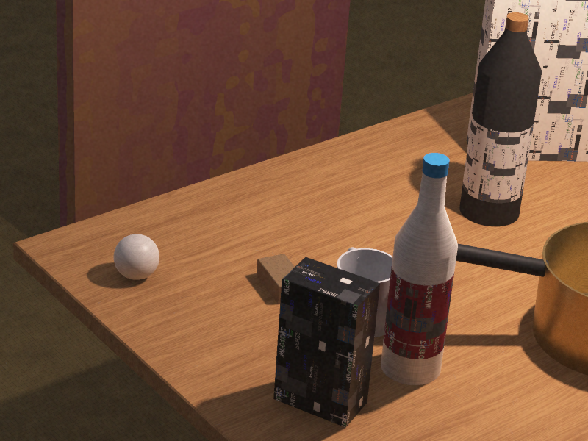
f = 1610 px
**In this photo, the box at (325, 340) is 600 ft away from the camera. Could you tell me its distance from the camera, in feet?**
Roughly 6.1 ft. The 600 ft figure must have the wrong number or unit.

